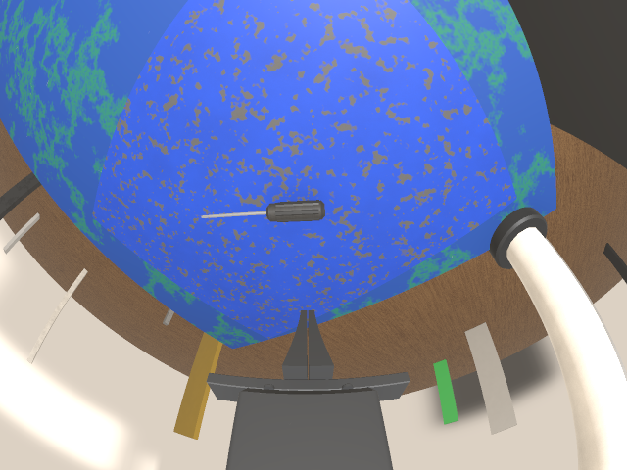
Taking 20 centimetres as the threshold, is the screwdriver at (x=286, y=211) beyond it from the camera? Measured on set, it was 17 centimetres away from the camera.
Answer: Nope
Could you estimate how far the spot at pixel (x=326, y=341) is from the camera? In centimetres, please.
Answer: Depth: 170.1 centimetres.
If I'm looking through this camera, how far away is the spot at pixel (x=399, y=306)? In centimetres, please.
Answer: 140.3 centimetres from the camera.
